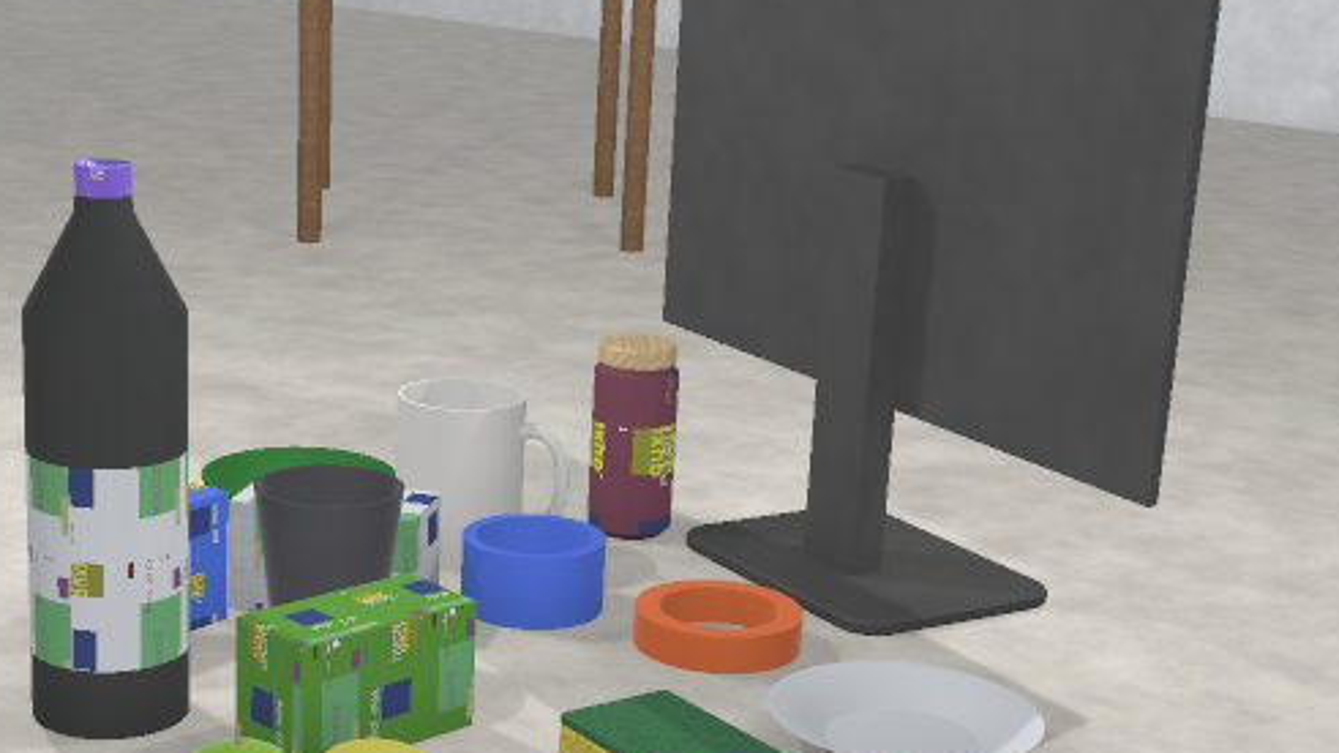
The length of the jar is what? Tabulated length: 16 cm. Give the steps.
True size = 16.0 cm (as stated)
So the length is 16.0 cm.
